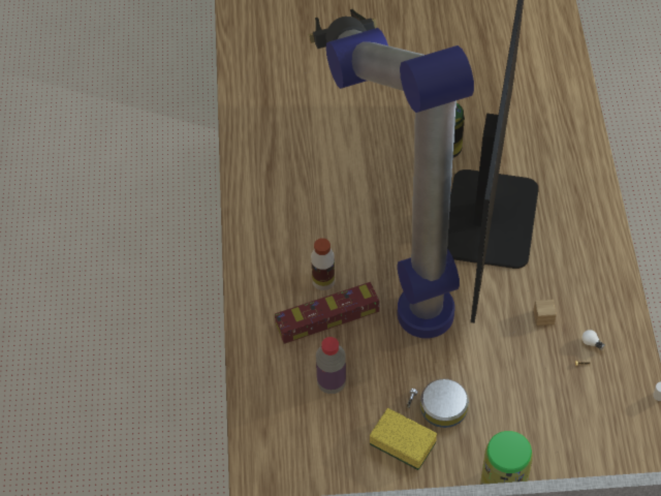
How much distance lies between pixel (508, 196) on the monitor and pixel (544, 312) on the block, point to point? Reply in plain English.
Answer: Looks like 29 centimetres.
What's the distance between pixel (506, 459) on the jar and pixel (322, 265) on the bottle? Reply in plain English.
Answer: Approximately 53 centimetres.
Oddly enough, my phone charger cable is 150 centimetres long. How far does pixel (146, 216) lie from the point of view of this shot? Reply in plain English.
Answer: I'd say 401 centimetres.
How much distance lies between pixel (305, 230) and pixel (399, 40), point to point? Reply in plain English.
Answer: Just about 54 centimetres.
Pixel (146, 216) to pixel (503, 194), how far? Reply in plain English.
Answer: Roughly 145 centimetres.
